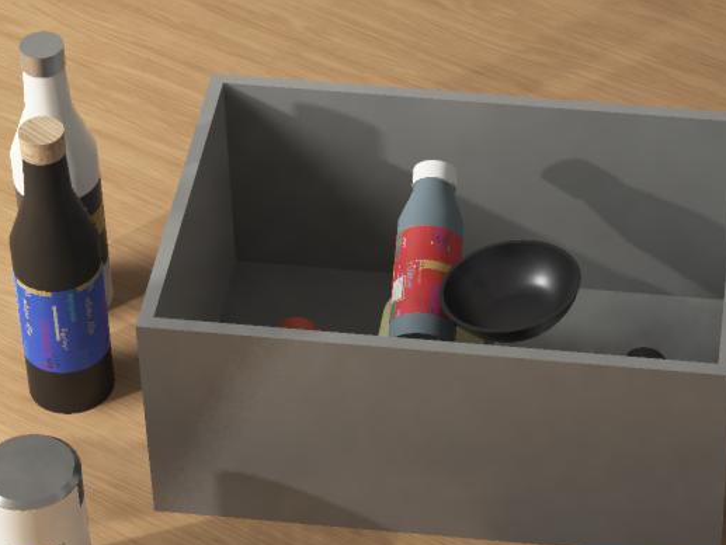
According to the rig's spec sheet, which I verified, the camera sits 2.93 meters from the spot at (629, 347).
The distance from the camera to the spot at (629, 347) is 2.93 meters.
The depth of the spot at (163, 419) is 2.71 meters.
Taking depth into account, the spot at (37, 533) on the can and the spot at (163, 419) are 0.17 meters apart.
